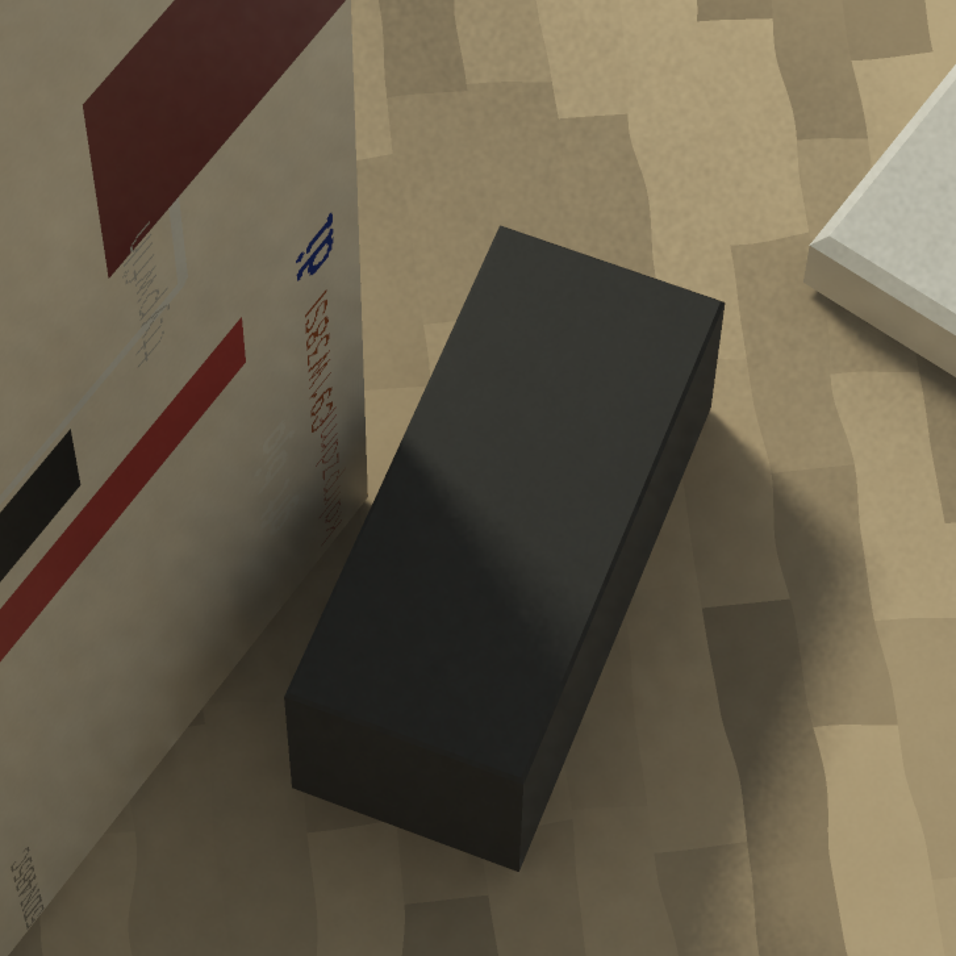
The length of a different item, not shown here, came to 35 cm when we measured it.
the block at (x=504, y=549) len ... 8 cm.
